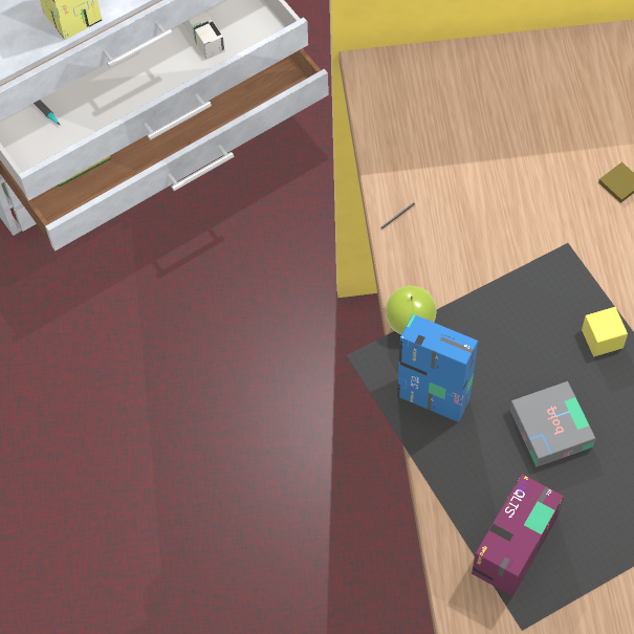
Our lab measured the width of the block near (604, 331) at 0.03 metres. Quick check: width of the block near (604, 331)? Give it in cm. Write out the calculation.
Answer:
Physical span = 3.0 cm (from the question)
So the width is 3.0 cm.
